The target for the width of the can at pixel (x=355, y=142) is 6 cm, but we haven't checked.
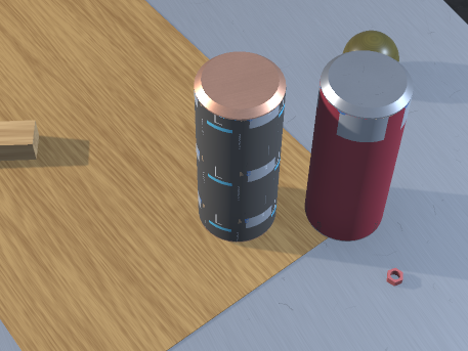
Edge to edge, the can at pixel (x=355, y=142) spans 5 cm.
